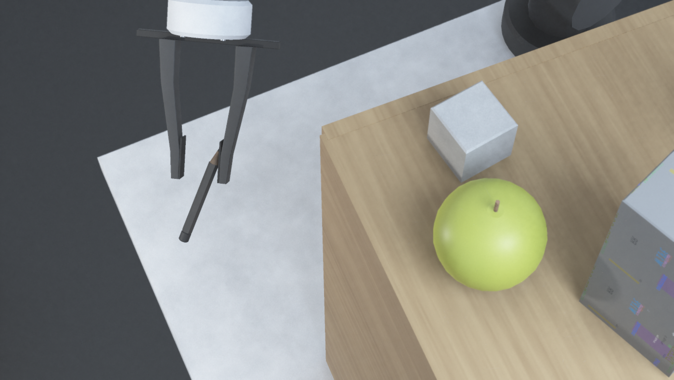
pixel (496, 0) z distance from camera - 222 centimetres.
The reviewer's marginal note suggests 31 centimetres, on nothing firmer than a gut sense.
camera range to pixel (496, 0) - 222 centimetres.
